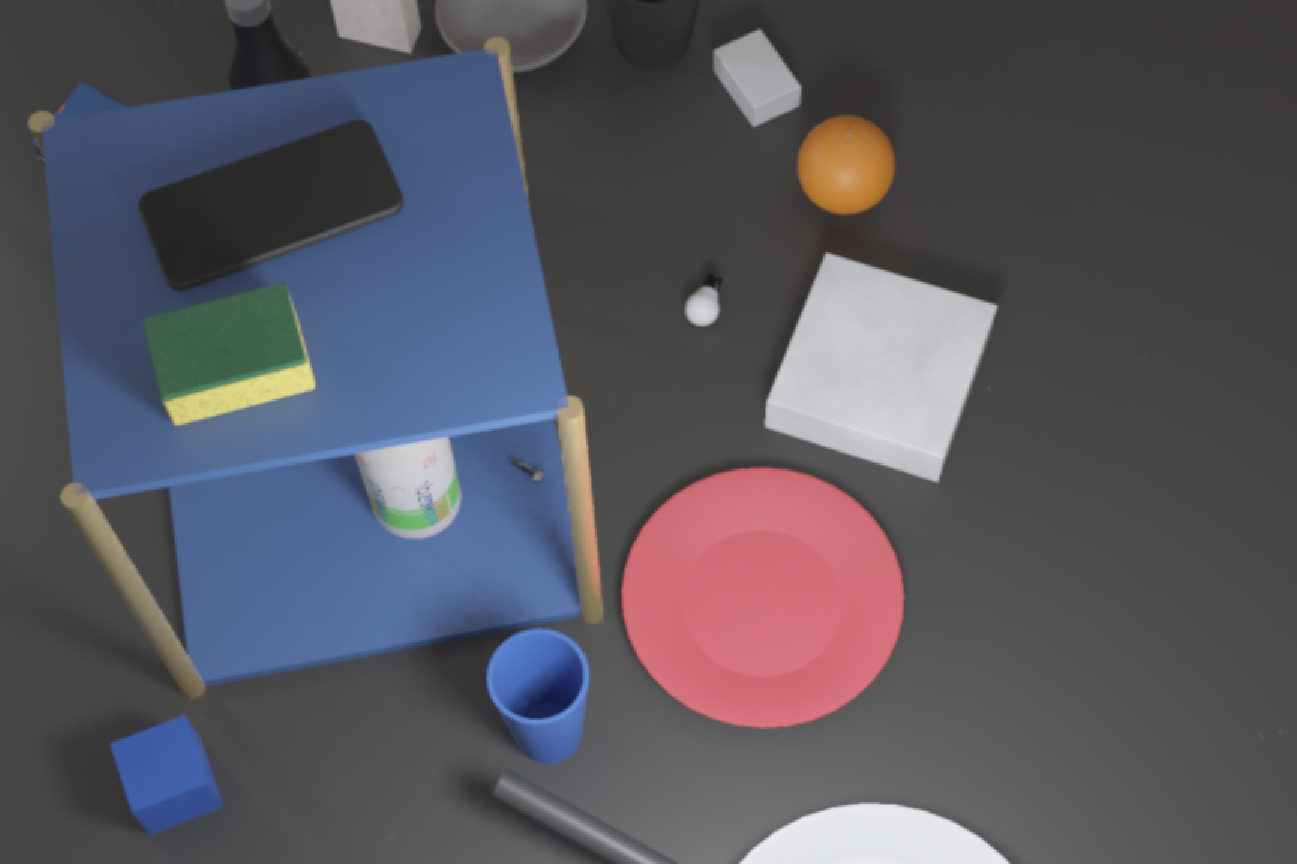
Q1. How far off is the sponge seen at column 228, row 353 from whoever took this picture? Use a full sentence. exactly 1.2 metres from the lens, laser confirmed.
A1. Along the camera's viewing axis, the sponge seen at column 228, row 353 is 1.2 metres out.

